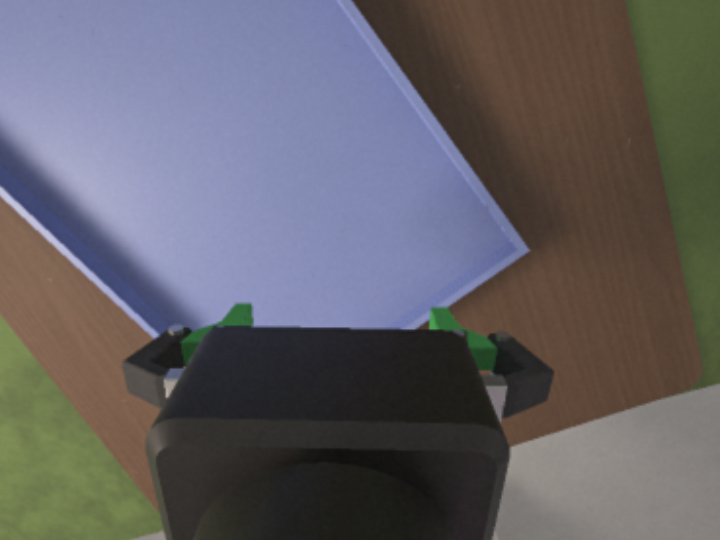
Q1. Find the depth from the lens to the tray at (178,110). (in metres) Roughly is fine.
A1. 0.21 metres.

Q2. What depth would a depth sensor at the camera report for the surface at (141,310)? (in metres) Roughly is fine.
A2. 0.24 metres.

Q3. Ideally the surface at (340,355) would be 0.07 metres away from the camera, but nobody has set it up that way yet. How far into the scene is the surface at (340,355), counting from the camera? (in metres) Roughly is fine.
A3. 0.1 metres.

